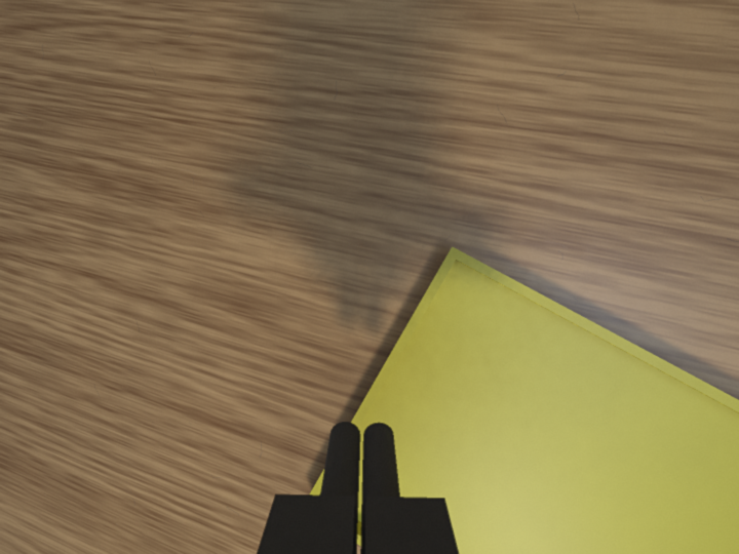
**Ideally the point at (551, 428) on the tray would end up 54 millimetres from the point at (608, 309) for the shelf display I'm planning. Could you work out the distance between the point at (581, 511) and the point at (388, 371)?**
In the real scene, the point at (581, 511) and the point at (388, 371) are separated by 111 millimetres, point to point.

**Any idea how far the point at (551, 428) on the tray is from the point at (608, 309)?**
The direct distance between the point at (551, 428) on the tray and the point at (608, 309) works out to 62 millimetres.

